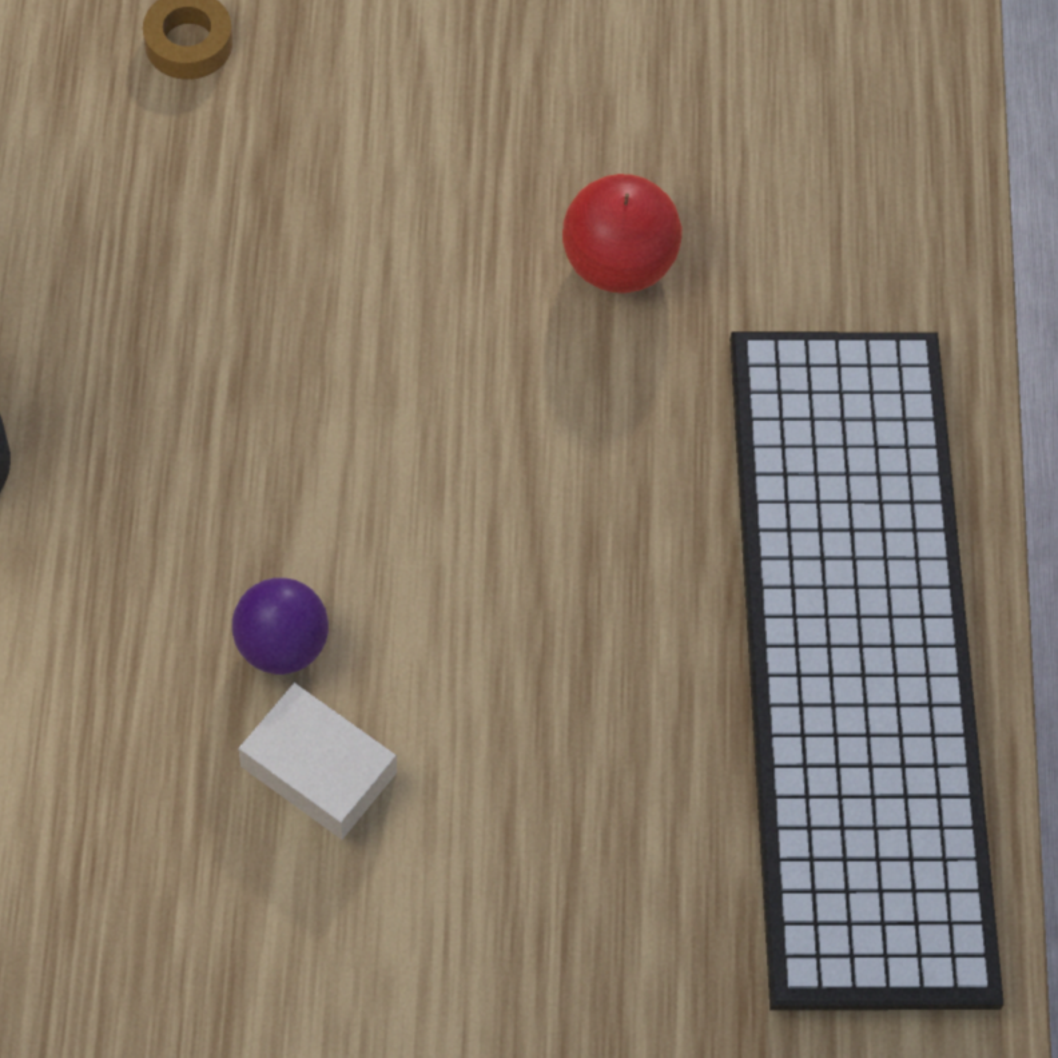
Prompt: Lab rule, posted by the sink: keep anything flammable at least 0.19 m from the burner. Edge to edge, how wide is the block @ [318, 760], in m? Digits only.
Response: 0.06

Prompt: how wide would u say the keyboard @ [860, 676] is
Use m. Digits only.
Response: 0.13

